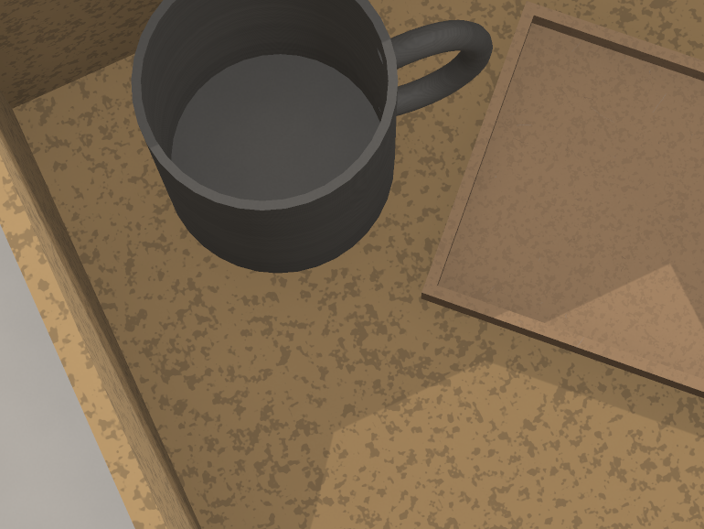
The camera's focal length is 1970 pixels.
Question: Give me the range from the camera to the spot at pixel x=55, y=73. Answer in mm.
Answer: about 703 millimetres

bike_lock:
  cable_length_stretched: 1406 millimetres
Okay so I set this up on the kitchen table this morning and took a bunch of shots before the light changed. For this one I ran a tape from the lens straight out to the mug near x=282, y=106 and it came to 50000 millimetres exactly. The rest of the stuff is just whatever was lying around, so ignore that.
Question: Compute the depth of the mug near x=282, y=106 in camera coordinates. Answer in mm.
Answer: 50000 millimetres can't be right. It looks like about 711 millimetres.

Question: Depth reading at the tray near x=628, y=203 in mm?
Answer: about 704 millimetres

